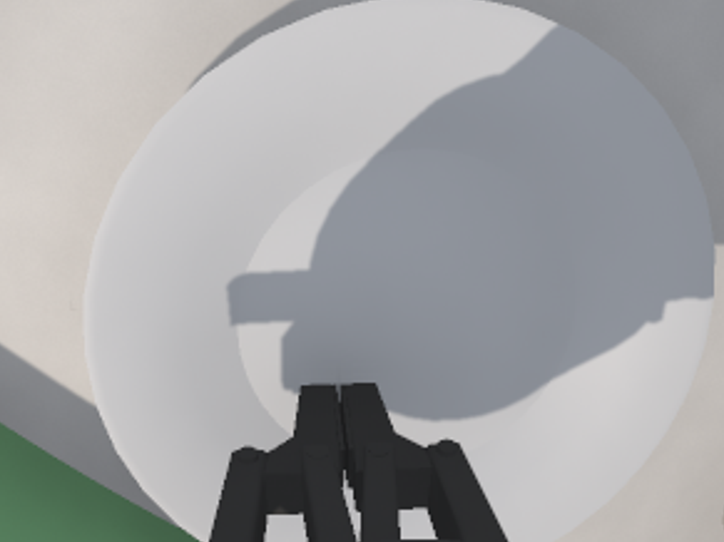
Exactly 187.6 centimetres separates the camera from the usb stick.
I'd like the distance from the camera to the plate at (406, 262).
16.6 centimetres

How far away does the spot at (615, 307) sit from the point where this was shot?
17.4 centimetres

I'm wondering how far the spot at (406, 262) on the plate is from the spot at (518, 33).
6.3 centimetres

